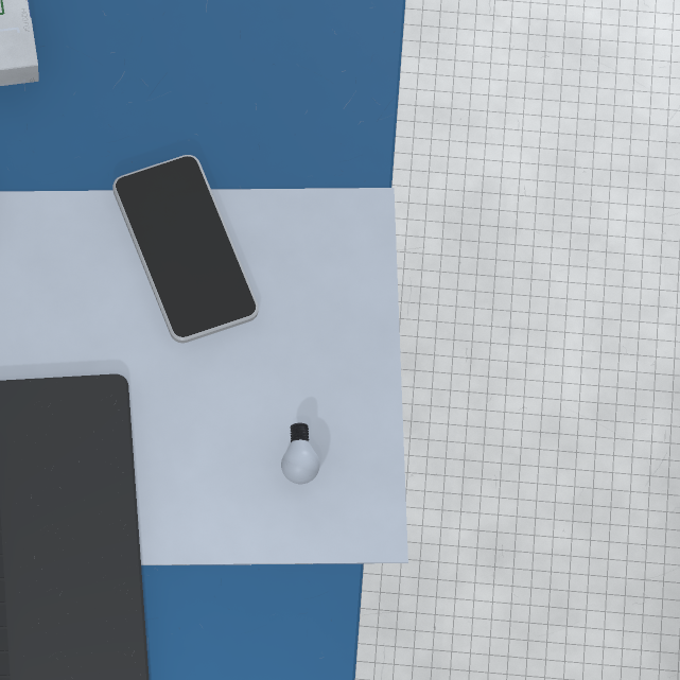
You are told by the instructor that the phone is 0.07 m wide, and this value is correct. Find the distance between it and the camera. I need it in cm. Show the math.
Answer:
True span ≈ 7.0 cm (your figure)
Endpoints: (142, 265), (227, 231)
Span in pixels = √((227 - 142)² + (265 - 231)²) = 92 px
Focal length ≈ 4780 px
Distance from the camera = focal length × true span / span in pixels = 4780 × 7.0 / 92 = 363.7 cm
